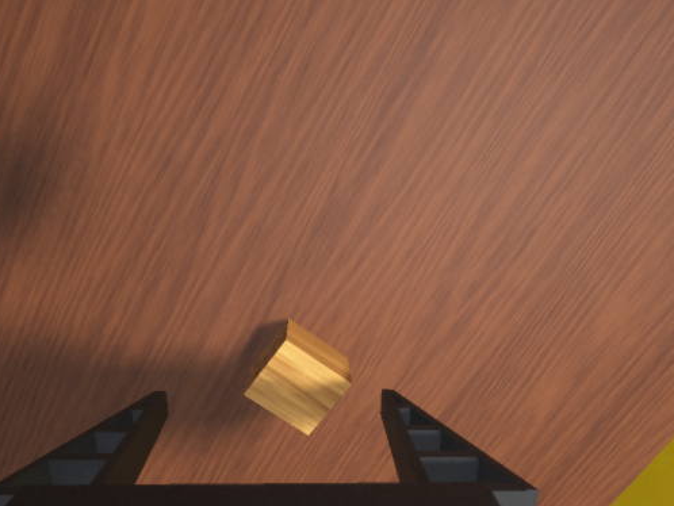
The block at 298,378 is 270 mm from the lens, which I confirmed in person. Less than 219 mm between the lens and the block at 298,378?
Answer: Nope
